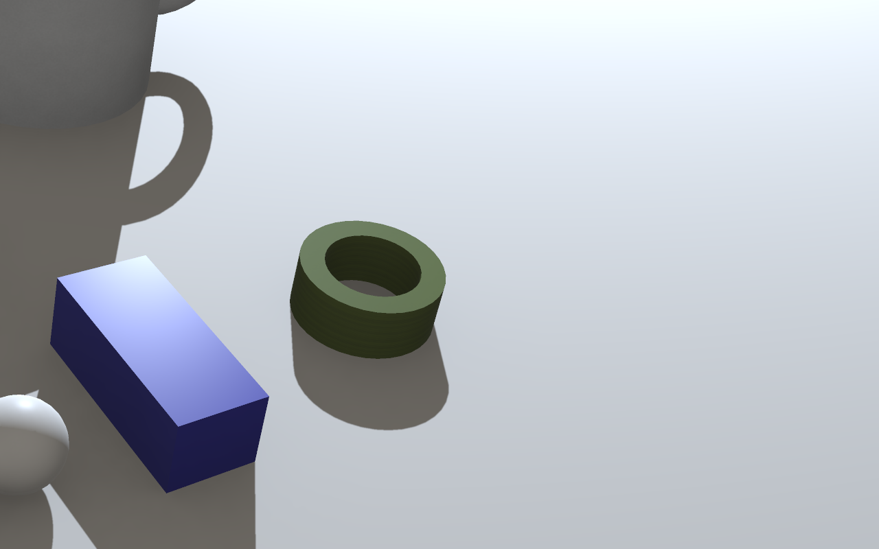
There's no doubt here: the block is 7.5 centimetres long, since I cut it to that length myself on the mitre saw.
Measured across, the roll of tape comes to 4.7 centimetres.
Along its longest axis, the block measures 7.5 centimetres.
